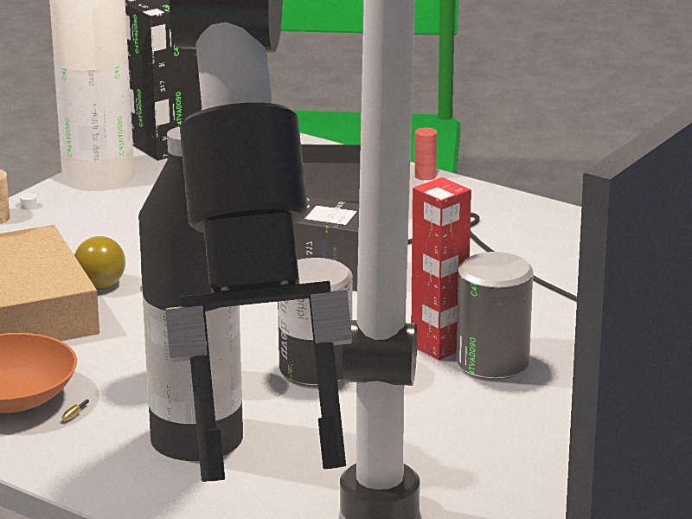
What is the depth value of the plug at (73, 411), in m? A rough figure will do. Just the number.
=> 1.9
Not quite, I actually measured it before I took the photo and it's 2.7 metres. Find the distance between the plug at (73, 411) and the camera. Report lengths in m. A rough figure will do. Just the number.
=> 2.7
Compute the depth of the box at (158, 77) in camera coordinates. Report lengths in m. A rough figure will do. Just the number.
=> 3.4
